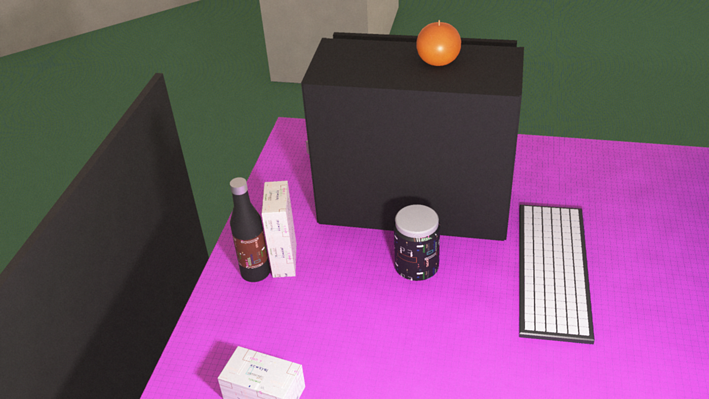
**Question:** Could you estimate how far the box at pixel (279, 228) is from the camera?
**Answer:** 4.6 feet

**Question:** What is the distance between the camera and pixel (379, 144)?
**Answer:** 4.7 feet

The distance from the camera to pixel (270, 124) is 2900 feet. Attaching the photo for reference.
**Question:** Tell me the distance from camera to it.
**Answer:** Roughly 10.5 feet. The 2900 feet figure must have the wrong number or unit.

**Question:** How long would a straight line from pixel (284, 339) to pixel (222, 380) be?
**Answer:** 0.5 feet

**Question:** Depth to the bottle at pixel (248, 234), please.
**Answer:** 4.6 feet

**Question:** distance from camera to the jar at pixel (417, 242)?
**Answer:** 4.6 feet

